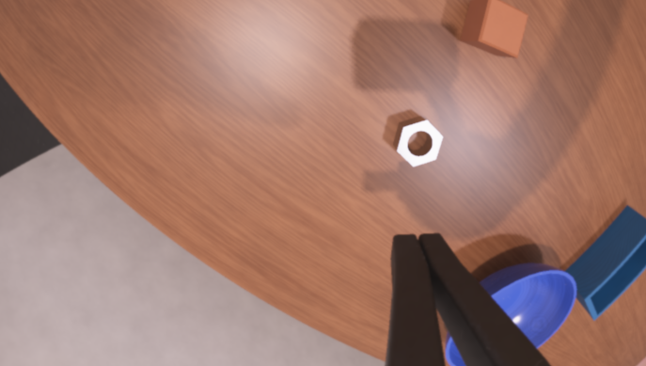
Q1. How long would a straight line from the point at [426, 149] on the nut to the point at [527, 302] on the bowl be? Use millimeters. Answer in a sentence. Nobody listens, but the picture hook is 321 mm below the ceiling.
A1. The point at [426, 149] on the nut and the point at [527, 302] on the bowl are 207 mm apart.

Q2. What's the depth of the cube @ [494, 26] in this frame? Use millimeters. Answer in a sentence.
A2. The cube @ [494, 26] has a depth from the camera of 137 mm.

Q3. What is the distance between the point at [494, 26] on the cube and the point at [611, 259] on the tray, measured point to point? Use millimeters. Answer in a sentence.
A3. Measured point to point, the point at [494, 26] on the cube and the point at [611, 259] on the tray are 255 mm apart.

